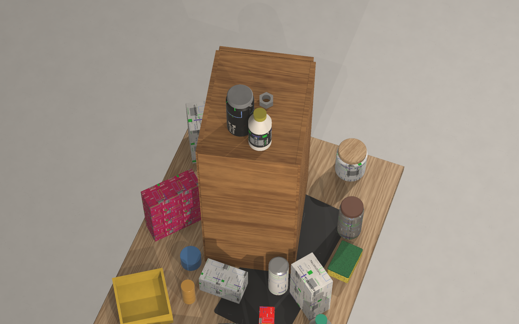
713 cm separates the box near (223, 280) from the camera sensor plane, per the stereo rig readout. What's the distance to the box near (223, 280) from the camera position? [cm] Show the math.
Depth ≈ 713.0 cm (given)
No estimate is needed, so the answer is 713.0 cm.
